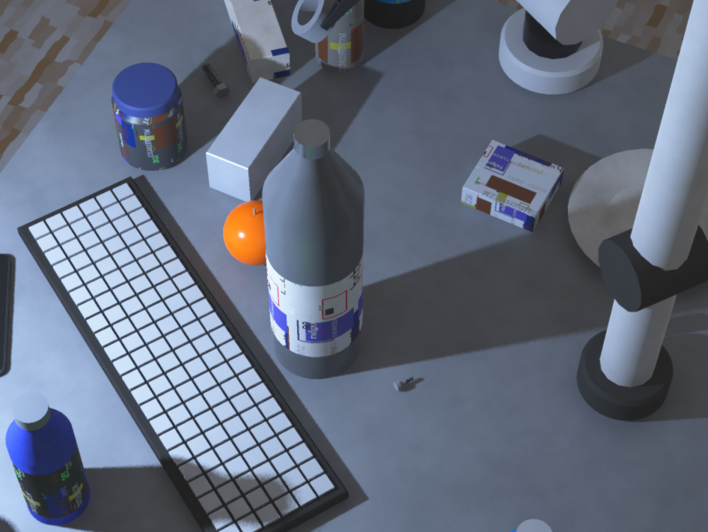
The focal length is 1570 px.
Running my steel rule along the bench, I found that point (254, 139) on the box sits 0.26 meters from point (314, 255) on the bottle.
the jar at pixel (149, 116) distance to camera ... 1.38 meters
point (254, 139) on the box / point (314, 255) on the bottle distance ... 0.26 meters
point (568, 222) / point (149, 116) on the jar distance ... 0.39 meters
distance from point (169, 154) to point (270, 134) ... 0.1 meters
